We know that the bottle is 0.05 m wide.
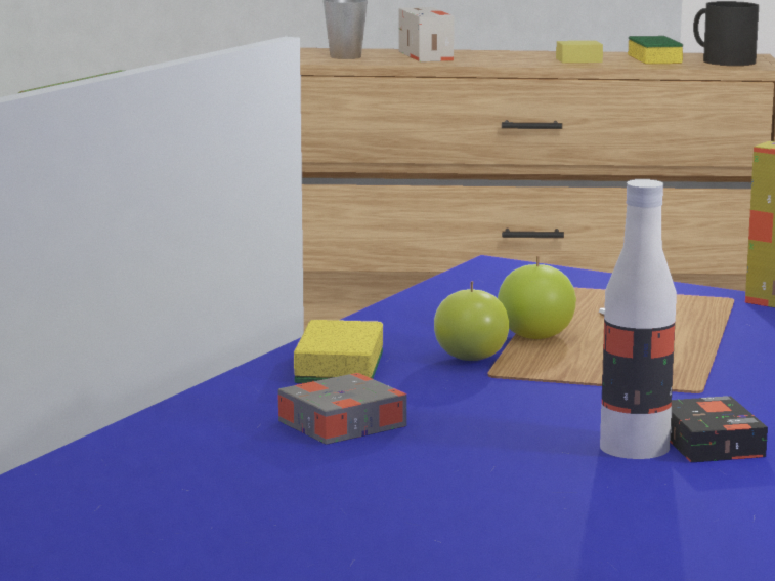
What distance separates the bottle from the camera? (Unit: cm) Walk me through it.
Actual size ≈ 5.0 cm (your figure)
Endpoints: (604, 317), (674, 320)
Size in the image = sqrt((674 - 604)^2 + (320 - 317)^2) = 70 px
Focal length ≈ 2030 px
Depth = focal length * actual size / size in the image = 2030 * 5.0 / 70 = 145.0 cm
